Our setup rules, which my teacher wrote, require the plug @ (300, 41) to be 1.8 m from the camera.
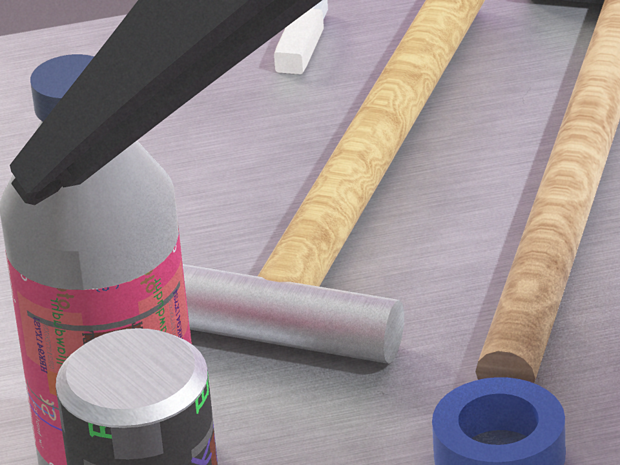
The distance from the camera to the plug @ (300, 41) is 1.42 m.
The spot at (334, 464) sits 1.18 m from the camera.
